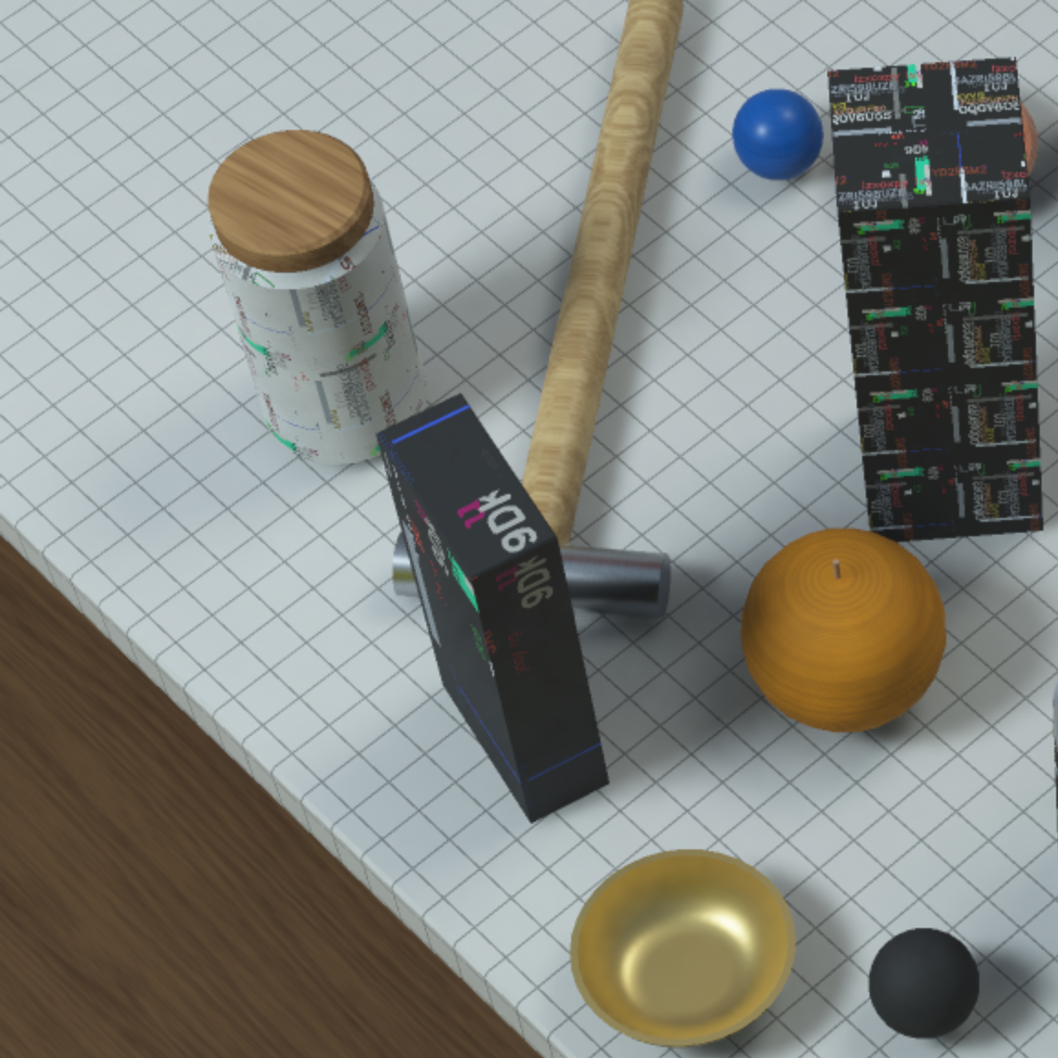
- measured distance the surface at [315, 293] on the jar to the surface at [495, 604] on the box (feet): 0.6
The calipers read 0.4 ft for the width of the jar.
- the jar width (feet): 0.4
